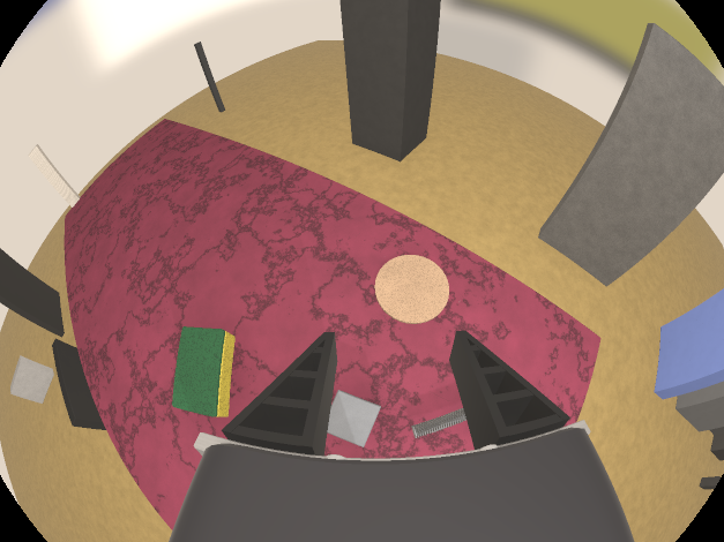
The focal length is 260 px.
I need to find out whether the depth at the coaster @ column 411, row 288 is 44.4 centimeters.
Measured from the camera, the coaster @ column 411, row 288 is 32.7 centimeters away.
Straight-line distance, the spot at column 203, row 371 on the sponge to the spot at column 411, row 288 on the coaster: 28.1 centimeters.
